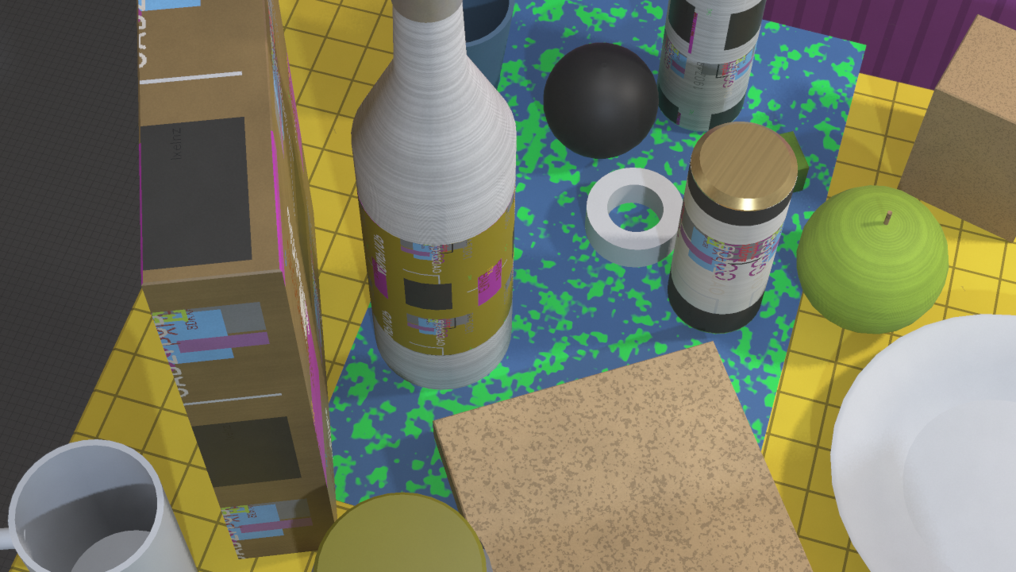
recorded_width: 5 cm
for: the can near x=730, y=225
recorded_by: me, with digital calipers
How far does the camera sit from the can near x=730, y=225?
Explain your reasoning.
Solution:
True size = 5.0 cm, as given
Opposite edges: (680, 215), (778, 240)
Apparent size = sqrt((778 - 680)**2 + (240 - 215)**2) = 101 px
Focal length ~ 1680 px
Depth = focal length * true size / apparent size = 1680 * 5.0 / 101 = 83.2 cm
